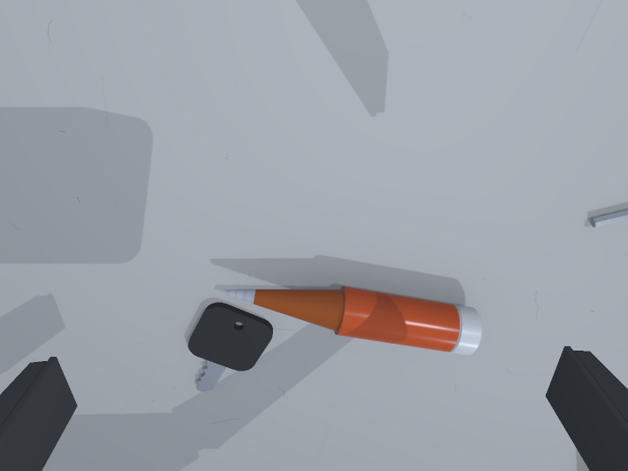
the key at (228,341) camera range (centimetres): 16
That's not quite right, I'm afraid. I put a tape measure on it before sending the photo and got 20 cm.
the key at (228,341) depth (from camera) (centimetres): 20
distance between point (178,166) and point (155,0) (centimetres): 5
